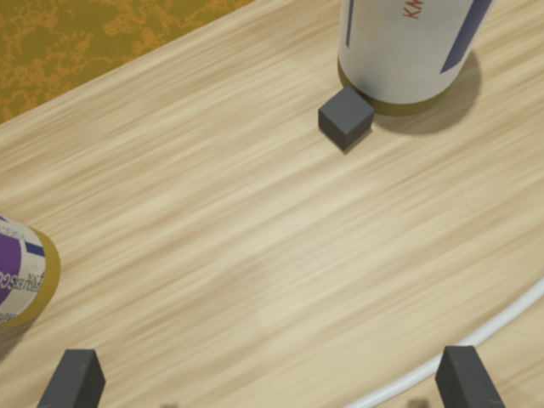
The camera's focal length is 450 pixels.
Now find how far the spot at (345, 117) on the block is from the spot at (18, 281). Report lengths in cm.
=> 17.9 centimeters
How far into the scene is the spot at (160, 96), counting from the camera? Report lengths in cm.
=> 27.5 centimeters
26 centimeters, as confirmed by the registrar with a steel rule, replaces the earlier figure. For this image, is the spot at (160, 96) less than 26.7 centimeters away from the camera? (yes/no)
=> Yes
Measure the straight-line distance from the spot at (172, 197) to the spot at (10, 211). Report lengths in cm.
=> 9.1 centimeters
